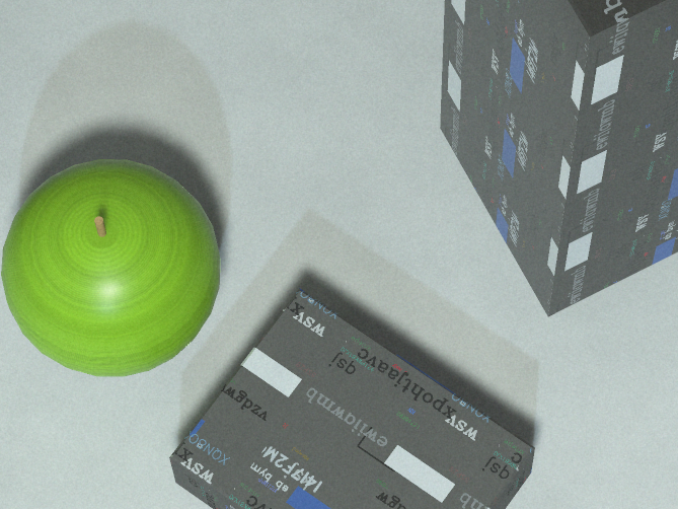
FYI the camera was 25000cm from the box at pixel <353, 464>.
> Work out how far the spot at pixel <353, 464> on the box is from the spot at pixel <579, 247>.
roughly 9.1cm
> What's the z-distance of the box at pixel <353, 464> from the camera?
About 85.9cm, going by the photo. Is 25000cm a typo?
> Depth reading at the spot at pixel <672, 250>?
The depth is 90.6cm.
